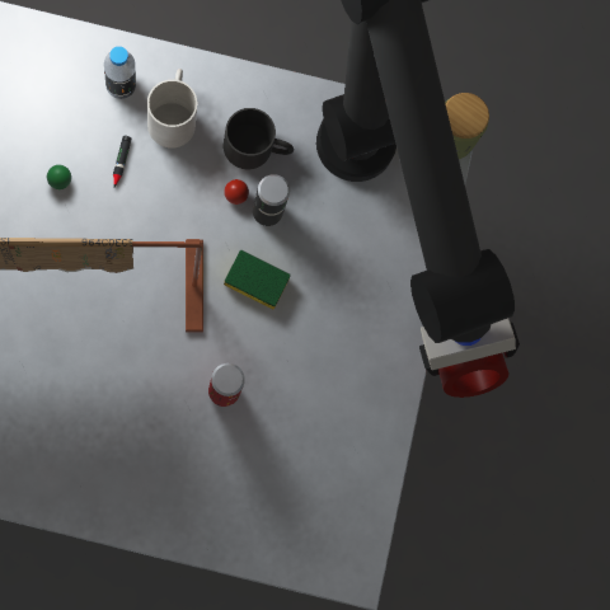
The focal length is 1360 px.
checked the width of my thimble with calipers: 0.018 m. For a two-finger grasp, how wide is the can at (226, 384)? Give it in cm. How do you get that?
Depth ≈ 214.9 cm
Endpoints: (211, 380), (241, 390)
Span in the image = sqrt((241 - 211)^2 + (390 - 380)^2) = 32 px
Real span = depth * span in the image / focal length = 214.9 * 32 / 1360 = 5.1 cm
